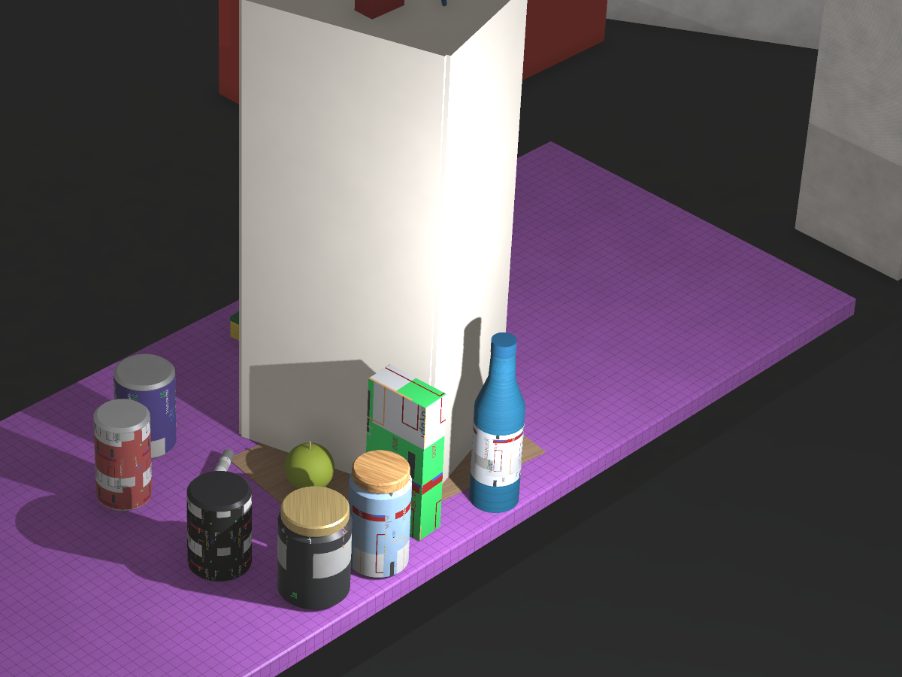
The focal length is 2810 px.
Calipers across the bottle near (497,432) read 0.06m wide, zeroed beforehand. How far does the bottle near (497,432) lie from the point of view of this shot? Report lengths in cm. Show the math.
Real size ≈ 6.0 cm (as stated)
Opposite edges: (474, 421), (523, 424)
Size in the image = √((523 - 474)² + (424 - 421)²) = 49 px
Depth = focal length × real size / size in the image = 2810 × 6.0 / 49 = 344.1 cm
